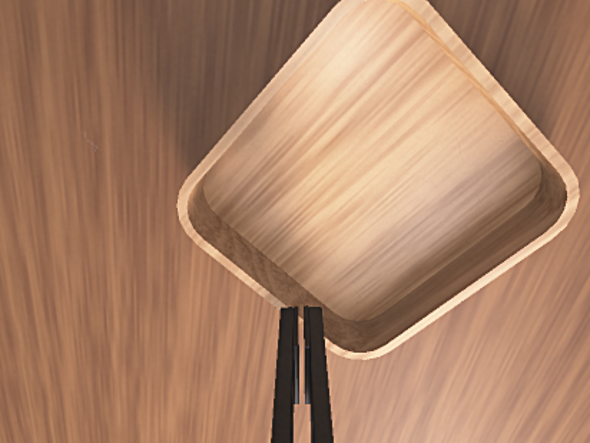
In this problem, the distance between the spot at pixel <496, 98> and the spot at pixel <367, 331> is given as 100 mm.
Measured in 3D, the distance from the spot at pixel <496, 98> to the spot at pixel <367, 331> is 100 mm.
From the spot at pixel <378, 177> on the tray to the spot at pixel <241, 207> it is 53 mm.
